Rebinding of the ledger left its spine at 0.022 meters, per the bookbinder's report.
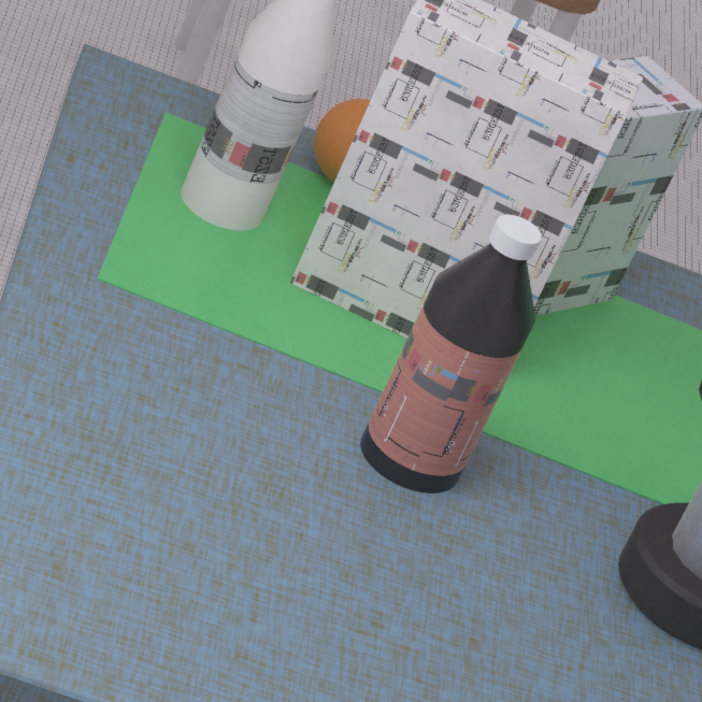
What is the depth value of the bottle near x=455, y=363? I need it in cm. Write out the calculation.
Real size ≈ 6.7 cm
Edge pixels: (412, 329), (508, 374)
Size in the image = √((508 - 412)² + (374 - 329)²) = 106 px
Focal length ≈ 3550 px
Depth = focal length × real size / size in the image = 3550 × 6.7 / 106 = 224.4 cm
